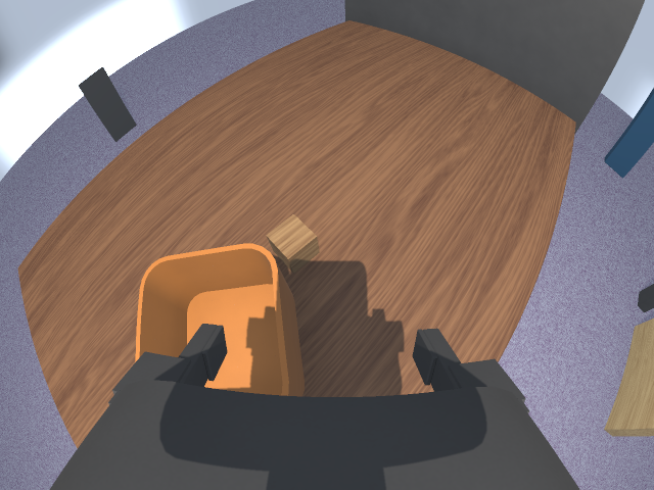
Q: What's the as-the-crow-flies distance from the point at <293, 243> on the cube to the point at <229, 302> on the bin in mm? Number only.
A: 79
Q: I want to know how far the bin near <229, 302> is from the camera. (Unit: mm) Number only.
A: 241
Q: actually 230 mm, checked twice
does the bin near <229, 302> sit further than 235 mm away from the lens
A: no
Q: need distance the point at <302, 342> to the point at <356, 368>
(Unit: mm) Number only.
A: 46
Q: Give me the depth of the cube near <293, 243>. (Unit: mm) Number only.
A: 223
